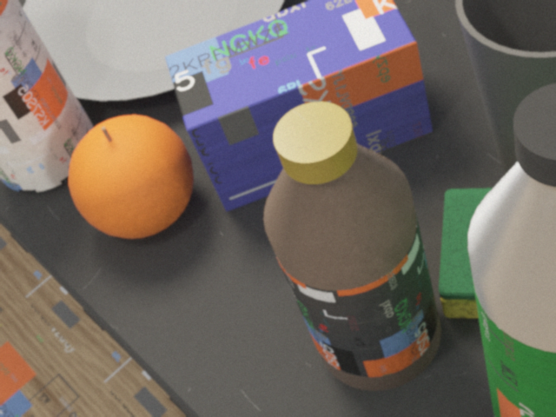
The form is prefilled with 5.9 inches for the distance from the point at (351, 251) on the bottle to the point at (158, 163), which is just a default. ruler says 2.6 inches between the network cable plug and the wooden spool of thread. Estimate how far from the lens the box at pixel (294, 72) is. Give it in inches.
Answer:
approx. 19.8 inches
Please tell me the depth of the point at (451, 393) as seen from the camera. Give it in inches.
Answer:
approx. 17.9 inches
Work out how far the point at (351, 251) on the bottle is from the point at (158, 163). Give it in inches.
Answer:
approx. 6.8 inches
